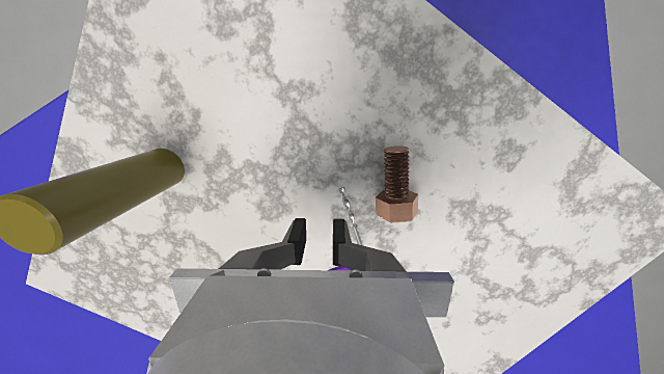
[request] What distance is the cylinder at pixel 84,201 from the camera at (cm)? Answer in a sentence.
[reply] The cylinder at pixel 84,201 has a depth from the camera of 10.8 cm.
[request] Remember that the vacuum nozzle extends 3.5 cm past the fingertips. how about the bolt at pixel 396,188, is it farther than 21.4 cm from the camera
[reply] nope
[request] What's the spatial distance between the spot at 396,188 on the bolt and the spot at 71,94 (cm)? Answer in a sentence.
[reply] In the real scene, the spot at 396,188 on the bolt and the spot at 71,94 are separated by 22 cm, point to point.
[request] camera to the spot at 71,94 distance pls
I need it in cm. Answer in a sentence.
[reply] The z-distance from the camera to the spot at 71,94 is 16.3 cm.
